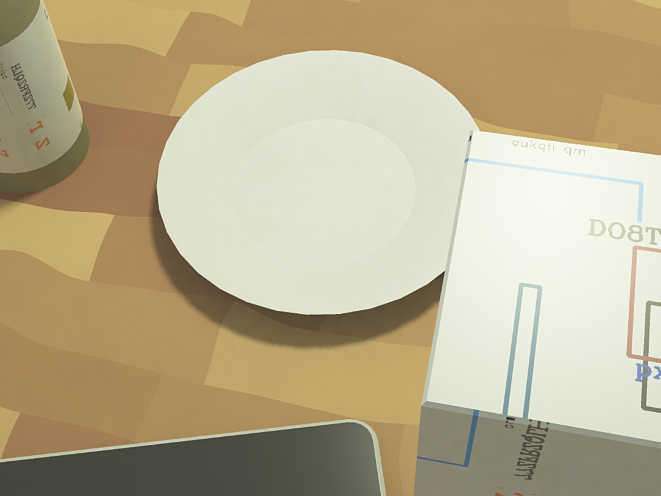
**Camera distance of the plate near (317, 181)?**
47.4 centimeters

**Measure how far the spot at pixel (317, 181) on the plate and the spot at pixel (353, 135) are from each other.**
3.2 centimeters

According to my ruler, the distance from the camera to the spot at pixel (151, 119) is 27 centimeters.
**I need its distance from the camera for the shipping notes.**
27 centimeters

